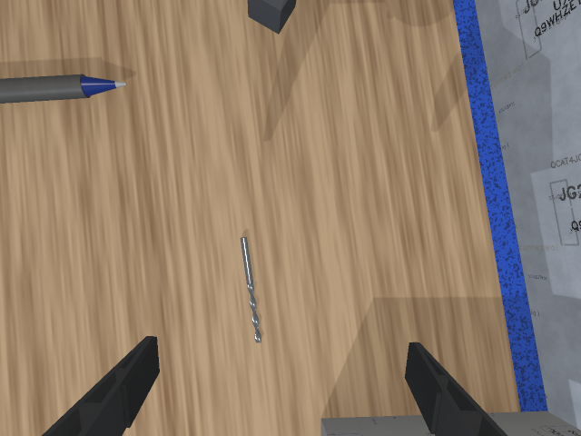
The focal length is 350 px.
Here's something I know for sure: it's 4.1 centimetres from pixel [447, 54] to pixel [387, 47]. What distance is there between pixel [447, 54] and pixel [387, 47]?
4.1 centimetres
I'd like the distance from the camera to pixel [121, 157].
~20.5 centimetres
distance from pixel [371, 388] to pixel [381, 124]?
~16.3 centimetres
